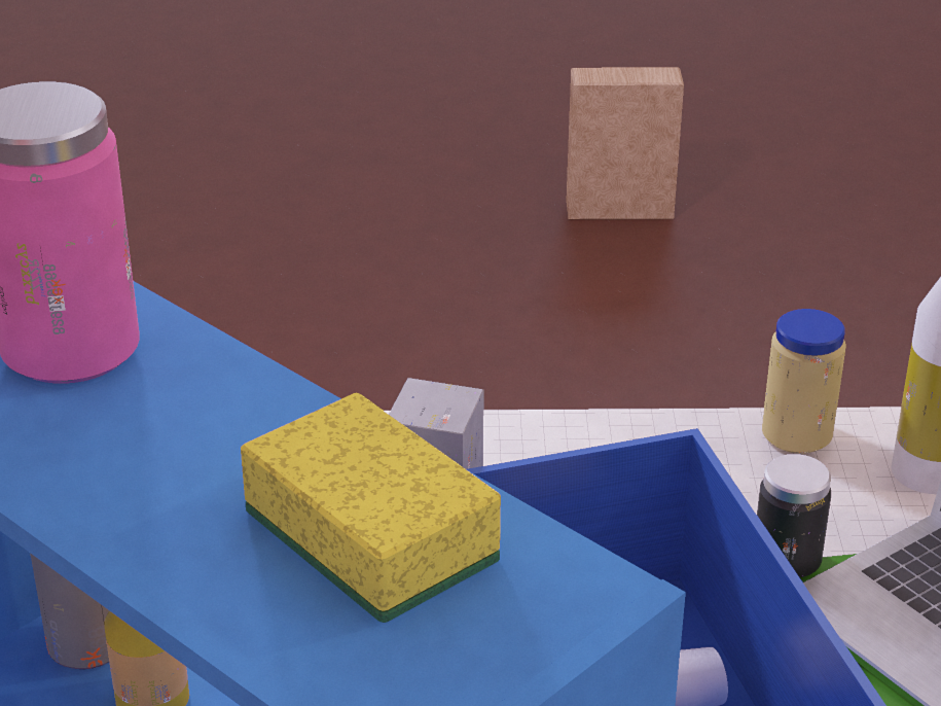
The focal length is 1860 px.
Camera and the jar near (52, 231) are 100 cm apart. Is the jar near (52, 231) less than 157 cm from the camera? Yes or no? Yes
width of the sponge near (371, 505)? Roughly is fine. 8 cm
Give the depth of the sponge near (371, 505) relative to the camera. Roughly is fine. 91 cm from the camera.
